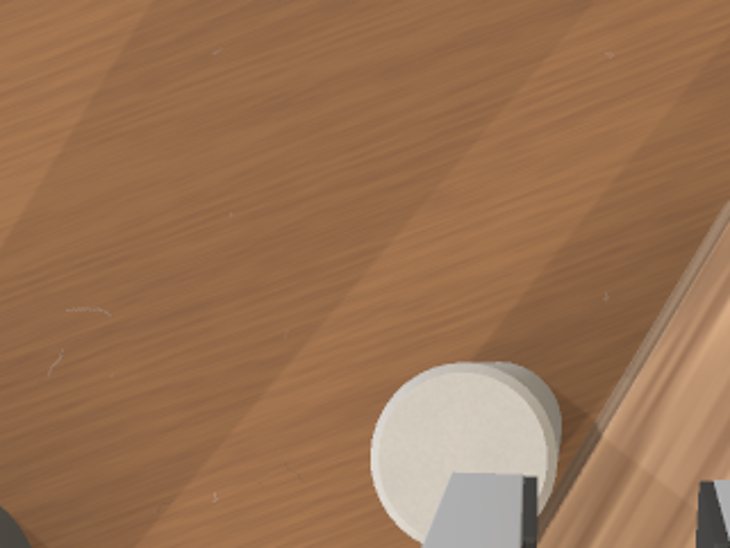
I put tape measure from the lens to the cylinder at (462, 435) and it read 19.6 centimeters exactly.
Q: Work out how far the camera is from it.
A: 19.6 centimeters, going by the figure you gave.
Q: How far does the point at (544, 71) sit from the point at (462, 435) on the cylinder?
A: It comes to 13.4 centimeters.
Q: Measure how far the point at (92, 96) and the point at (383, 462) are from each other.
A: I get 16.4 centimeters.
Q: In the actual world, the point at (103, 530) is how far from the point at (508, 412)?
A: It comes to 15.2 centimeters.
